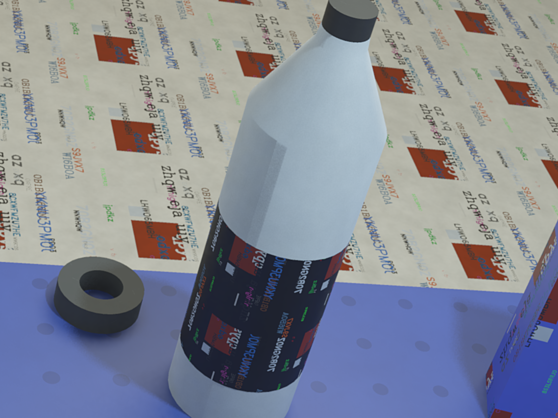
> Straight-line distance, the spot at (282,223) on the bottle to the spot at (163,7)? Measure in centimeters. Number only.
247.3
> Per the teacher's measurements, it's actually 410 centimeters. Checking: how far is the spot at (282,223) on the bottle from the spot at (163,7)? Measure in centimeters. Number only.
410
